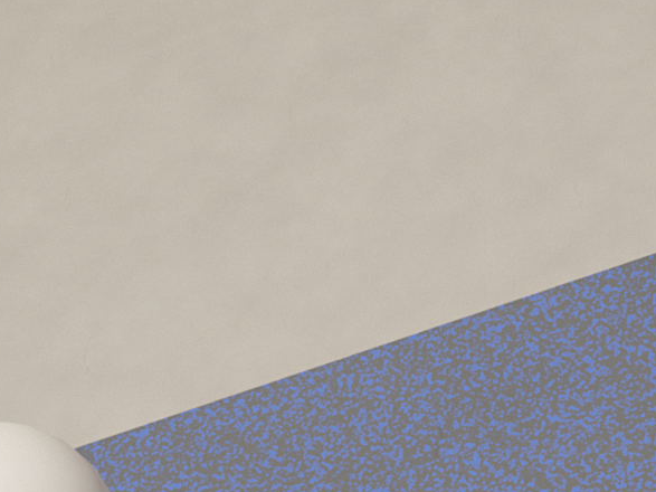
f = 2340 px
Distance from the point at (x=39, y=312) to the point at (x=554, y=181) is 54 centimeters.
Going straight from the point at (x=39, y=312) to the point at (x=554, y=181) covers 54 centimeters.
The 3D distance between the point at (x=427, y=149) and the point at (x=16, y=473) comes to 165 centimeters.
